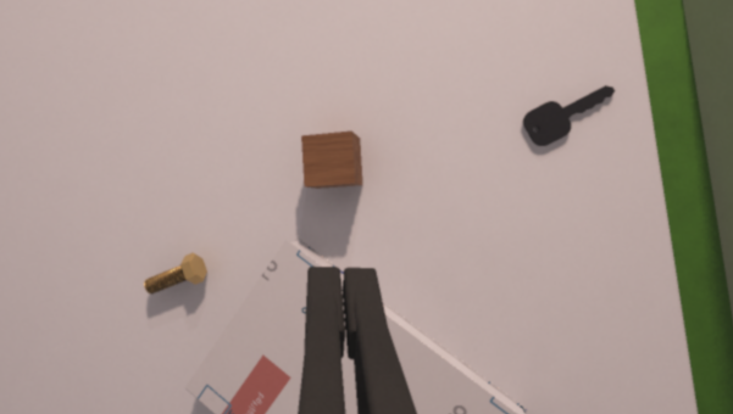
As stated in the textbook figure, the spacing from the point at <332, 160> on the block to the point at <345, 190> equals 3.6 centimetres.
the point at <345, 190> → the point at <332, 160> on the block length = 3.6 centimetres
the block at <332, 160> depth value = 28.8 centimetres
